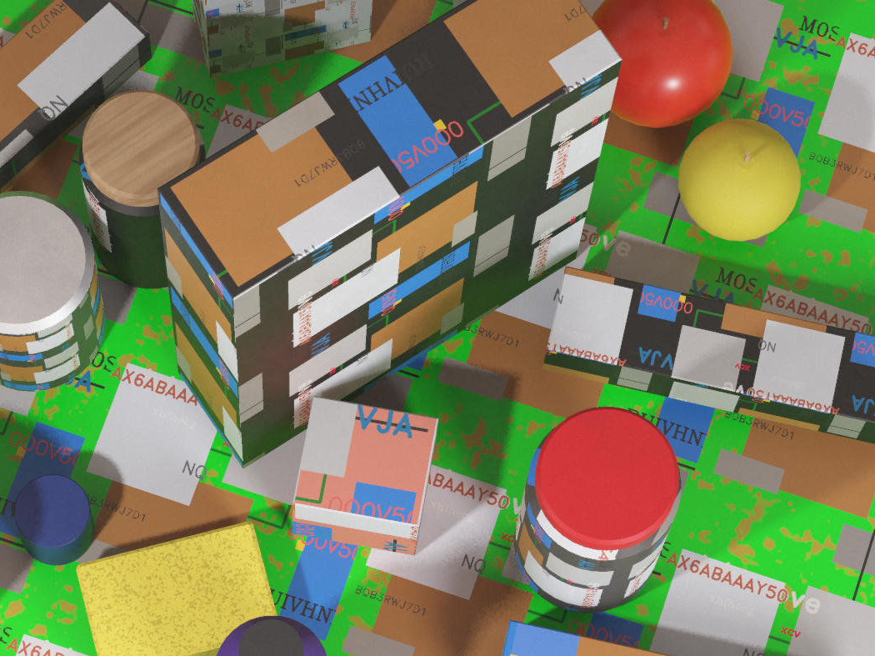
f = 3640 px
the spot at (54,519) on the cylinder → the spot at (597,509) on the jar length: 0.3m
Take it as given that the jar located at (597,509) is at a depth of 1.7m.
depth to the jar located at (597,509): 1.7m
